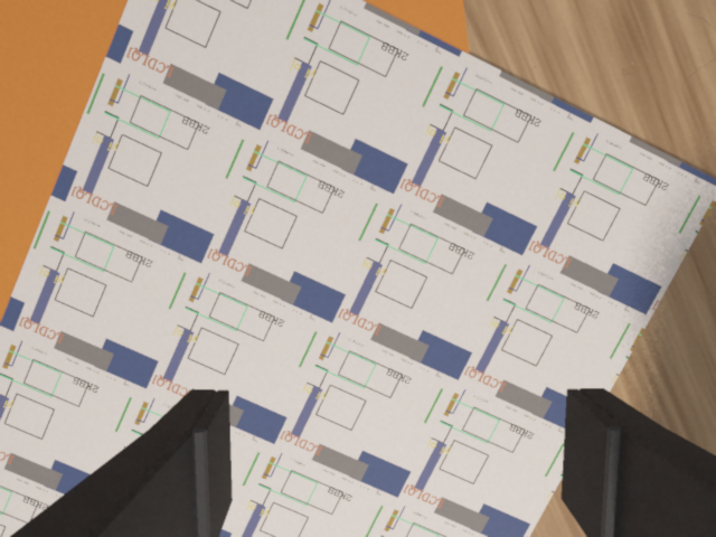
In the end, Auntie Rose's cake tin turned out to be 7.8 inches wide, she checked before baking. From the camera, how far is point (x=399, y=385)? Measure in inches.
Approx. 8.5 inches
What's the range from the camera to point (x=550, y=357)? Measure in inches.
Approx. 8.4 inches
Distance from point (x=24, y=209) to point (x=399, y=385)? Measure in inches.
Approx. 5.7 inches
